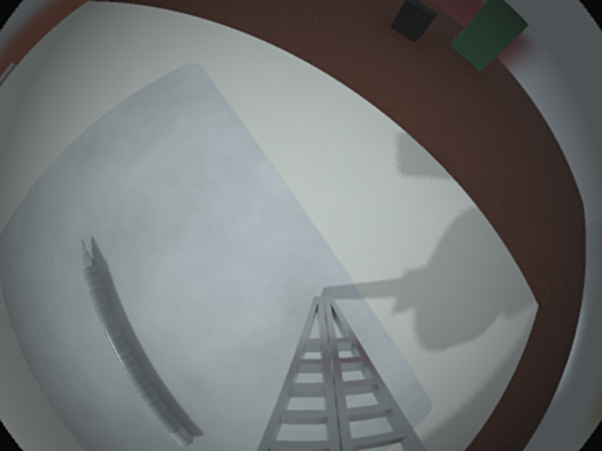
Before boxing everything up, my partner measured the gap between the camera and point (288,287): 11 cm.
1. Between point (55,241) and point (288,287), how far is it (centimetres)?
17 cm
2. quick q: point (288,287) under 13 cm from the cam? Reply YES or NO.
YES
